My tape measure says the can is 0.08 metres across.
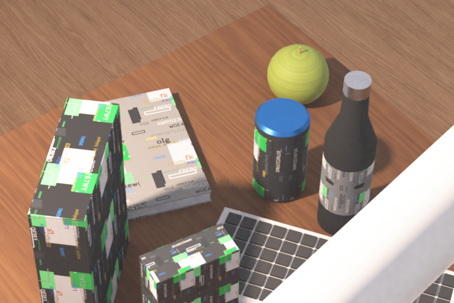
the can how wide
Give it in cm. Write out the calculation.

Real size ~ 8.0 cm (as stated)
Answer: 8.0 cm
